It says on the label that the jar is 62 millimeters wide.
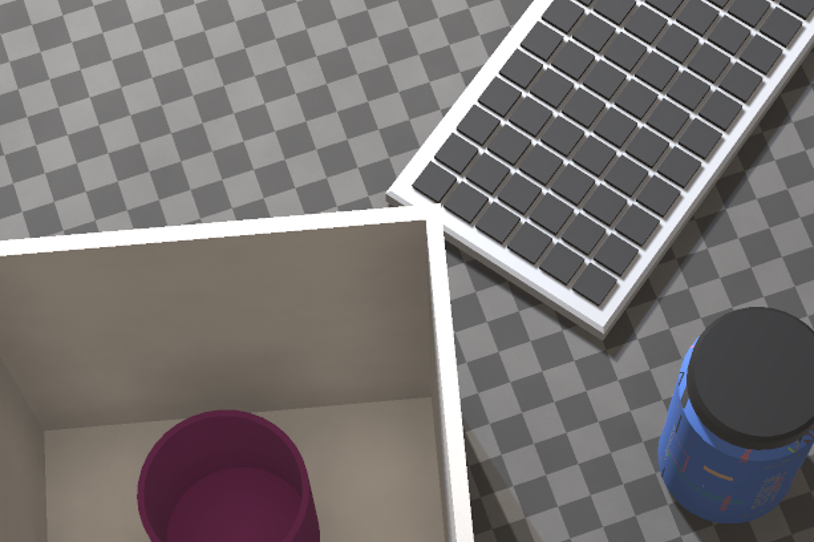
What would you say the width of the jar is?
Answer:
62 millimeters
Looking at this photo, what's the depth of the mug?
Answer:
That's 998 millimeters.
